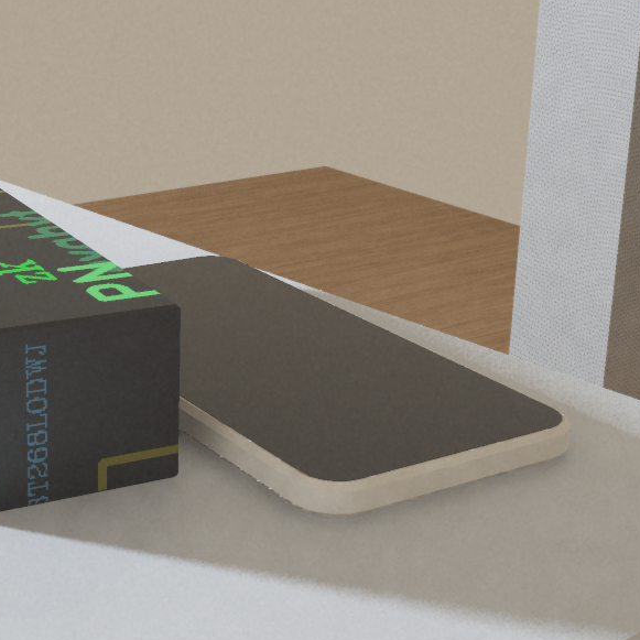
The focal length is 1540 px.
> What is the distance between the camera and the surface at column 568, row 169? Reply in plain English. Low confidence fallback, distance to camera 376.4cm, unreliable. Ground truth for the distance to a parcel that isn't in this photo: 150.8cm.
Maybe 321cm.
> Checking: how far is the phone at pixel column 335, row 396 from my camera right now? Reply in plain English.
The phone at pixel column 335, row 396 sits about 36.3cm away.
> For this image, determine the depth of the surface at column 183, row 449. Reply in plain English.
About 35cm from the camera.
